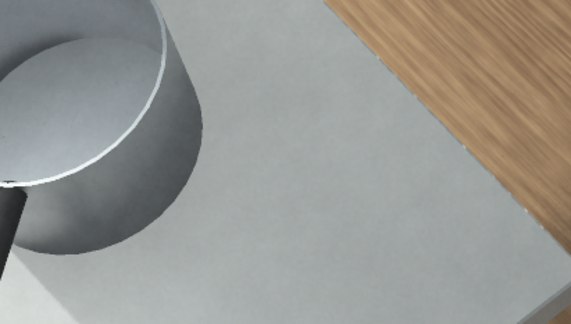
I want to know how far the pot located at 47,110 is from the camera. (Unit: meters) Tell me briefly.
Depth: 1.55 m.

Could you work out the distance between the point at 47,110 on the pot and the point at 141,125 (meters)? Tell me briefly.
Roughly 0.18 m.

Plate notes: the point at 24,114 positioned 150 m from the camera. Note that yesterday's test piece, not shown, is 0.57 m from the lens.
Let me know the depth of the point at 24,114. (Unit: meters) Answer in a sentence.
It looks closer to 1.55 m, so I'd double-check that 150 m.

